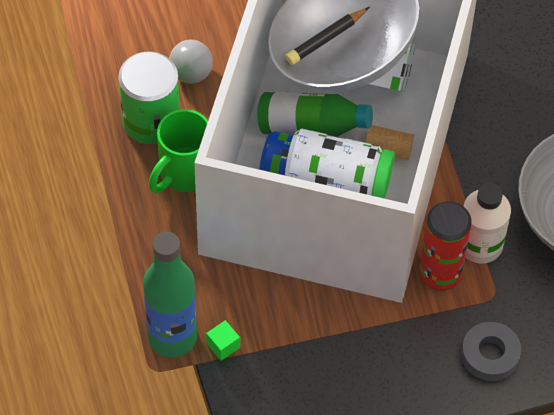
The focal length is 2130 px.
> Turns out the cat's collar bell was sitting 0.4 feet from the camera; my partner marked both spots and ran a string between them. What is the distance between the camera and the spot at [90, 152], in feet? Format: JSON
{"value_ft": 12.1}
